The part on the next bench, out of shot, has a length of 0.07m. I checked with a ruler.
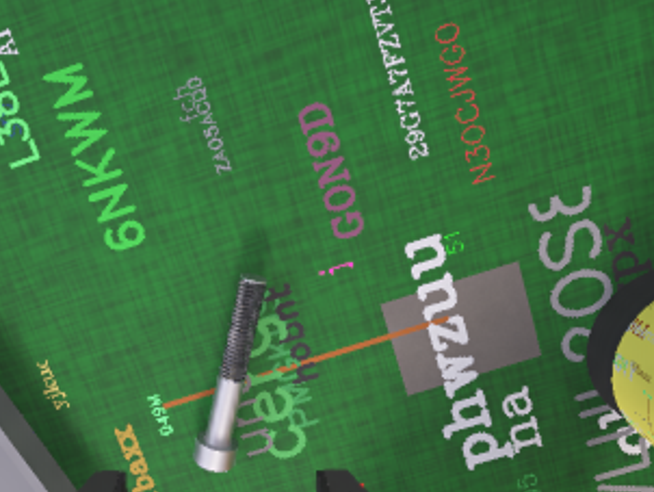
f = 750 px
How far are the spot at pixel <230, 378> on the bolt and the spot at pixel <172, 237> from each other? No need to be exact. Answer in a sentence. Taking depth into account, the spot at pixel <230, 378> on the bolt and the spot at pixel <172, 237> are 0.04m apart.
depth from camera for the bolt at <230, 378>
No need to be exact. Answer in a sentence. Along the camera's viewing axis, the bolt at <230, 378> is 0.2m out.
